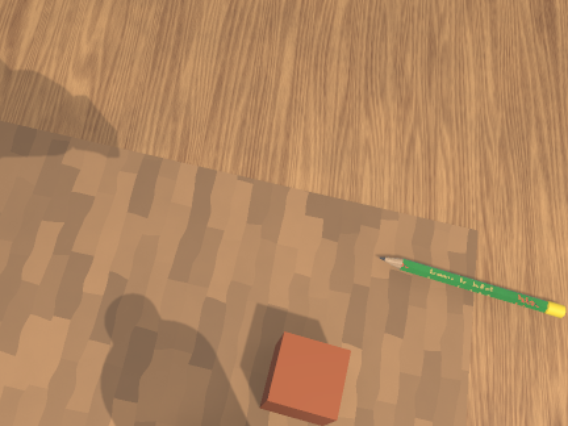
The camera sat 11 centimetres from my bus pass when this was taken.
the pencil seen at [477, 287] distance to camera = 45.5 centimetres
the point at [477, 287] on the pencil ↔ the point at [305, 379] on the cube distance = 15.8 centimetres
